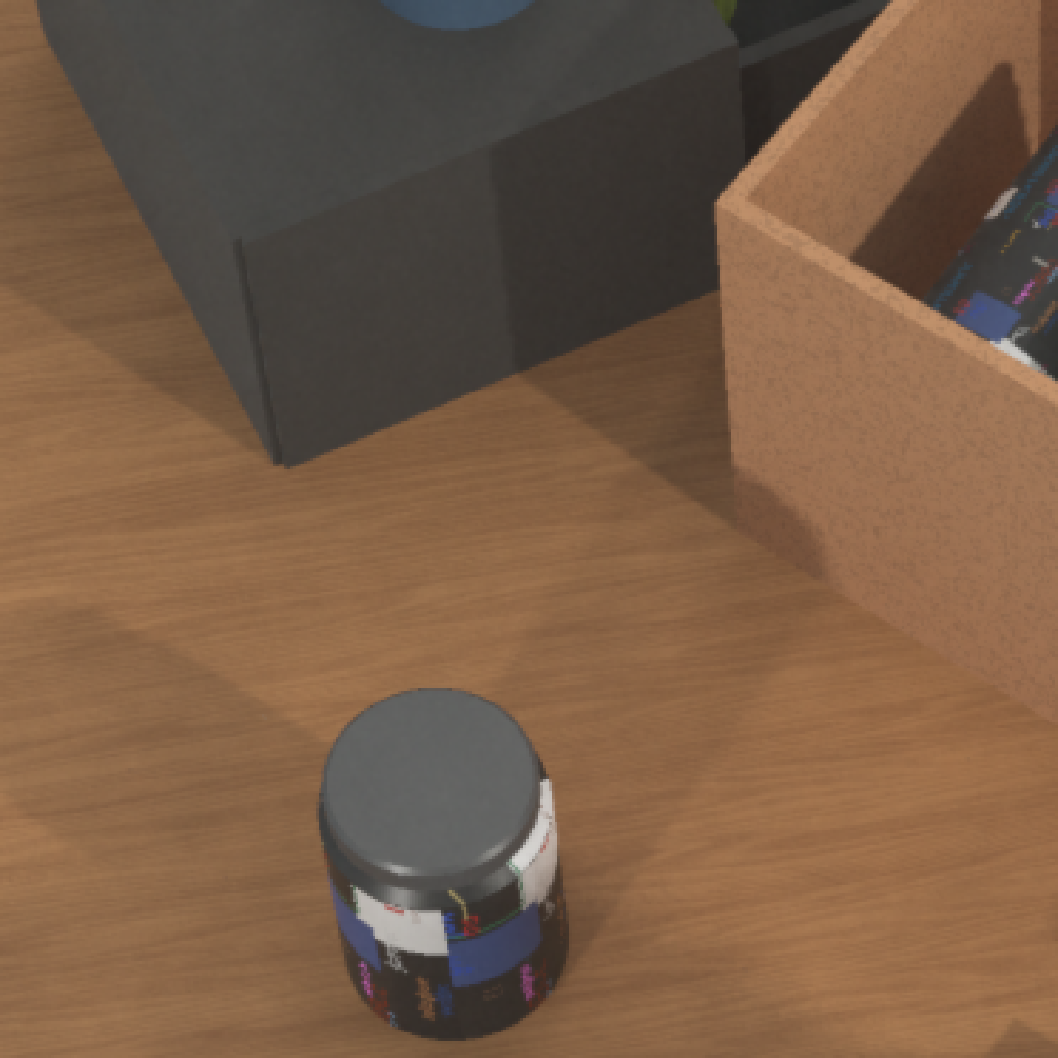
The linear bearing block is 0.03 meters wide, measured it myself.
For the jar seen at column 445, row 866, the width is 0.08 meters.
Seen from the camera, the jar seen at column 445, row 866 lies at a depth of 2.16 meters.
